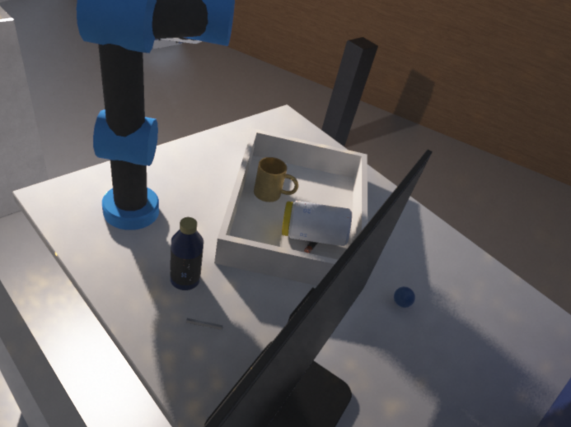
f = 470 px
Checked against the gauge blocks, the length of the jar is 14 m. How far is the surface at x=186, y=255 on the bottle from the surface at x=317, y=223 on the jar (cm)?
Approximately 29 cm.

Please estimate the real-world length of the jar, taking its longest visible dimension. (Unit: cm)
It looks closer to 14 cm, so I'd double-check that 14 m.

